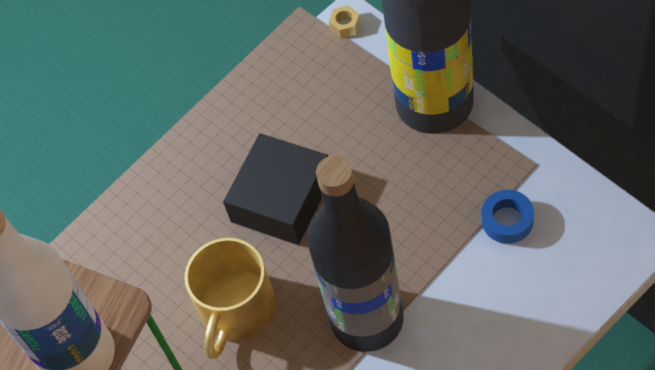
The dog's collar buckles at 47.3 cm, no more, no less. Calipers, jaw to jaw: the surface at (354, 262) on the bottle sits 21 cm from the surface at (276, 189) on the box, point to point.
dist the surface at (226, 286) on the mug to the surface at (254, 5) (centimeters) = 95
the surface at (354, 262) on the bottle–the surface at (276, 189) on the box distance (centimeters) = 21
